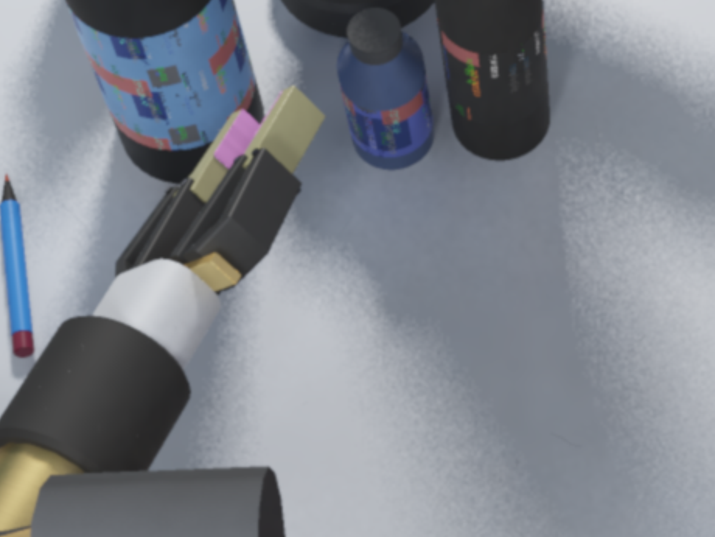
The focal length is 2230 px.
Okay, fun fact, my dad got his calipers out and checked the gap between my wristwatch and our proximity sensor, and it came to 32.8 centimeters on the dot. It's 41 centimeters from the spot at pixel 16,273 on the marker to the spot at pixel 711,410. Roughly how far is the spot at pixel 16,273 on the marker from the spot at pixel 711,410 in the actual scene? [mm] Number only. 410
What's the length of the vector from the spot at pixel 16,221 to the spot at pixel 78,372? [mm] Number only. 343
